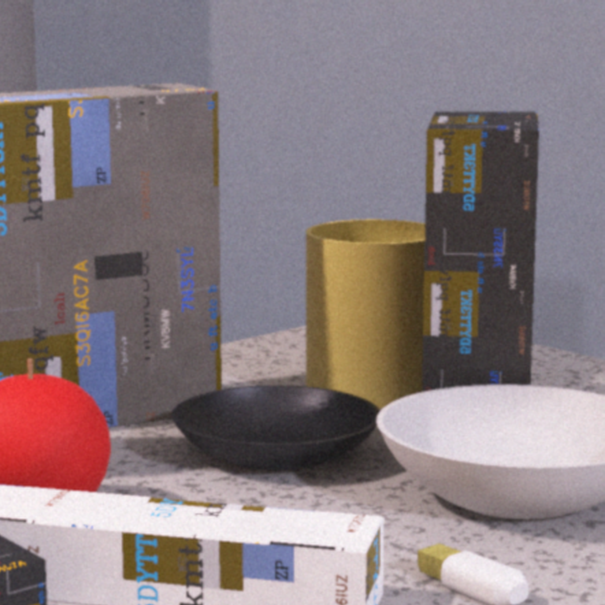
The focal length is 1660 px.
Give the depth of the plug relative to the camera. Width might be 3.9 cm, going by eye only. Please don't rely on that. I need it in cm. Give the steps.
True span ≈ 1.8 cm
Endpoints: (465, 593), (479, 556)
Apparent span = √((479 - 465)² + (593 - 556)²) = 40 px
Distance from the camera = focal length × true span / apparent span = 1660 × 1.8 / 40 = 74.7 cm
